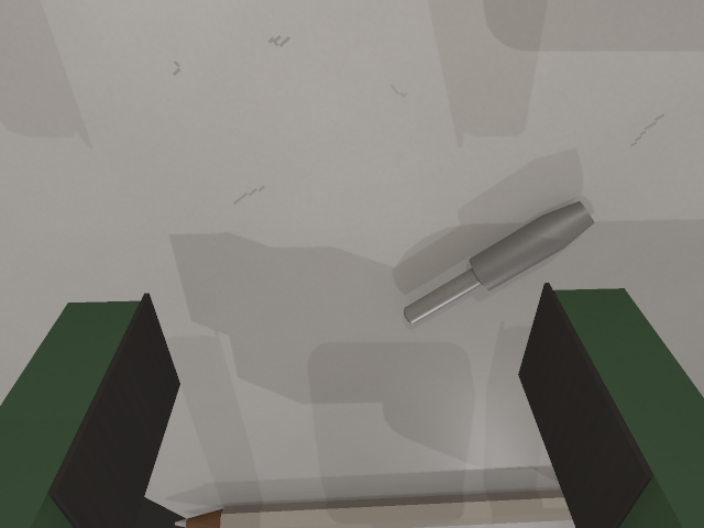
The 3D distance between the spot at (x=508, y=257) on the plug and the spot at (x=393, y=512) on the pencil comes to 9.6 cm.
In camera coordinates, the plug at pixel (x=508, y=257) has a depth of 9.4 cm.
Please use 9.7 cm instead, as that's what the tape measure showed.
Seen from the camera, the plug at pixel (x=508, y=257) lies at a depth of 9.7 cm.
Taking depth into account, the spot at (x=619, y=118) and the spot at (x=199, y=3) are 7.4 cm apart.
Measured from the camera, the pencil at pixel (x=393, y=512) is 15.4 cm away.
